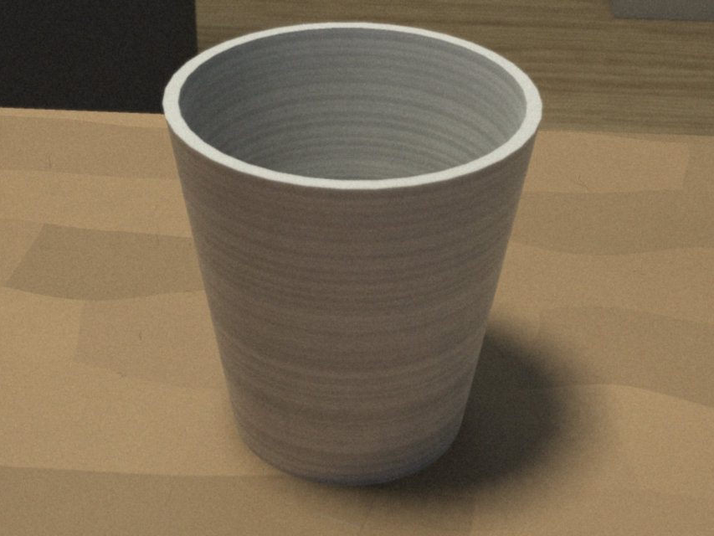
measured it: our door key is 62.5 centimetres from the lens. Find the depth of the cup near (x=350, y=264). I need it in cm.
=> approx. 25.3 centimetres
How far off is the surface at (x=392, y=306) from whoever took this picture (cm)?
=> approx. 26.1 centimetres
